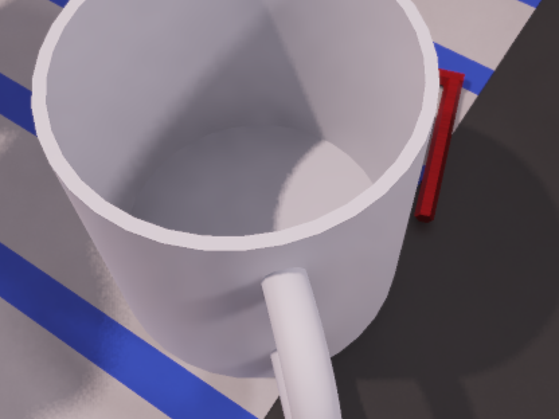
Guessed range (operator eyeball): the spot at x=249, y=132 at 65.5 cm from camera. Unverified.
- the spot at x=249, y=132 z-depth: 25.6 cm
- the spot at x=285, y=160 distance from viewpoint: 25.1 cm
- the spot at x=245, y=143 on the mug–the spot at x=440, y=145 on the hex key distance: 6.5 cm
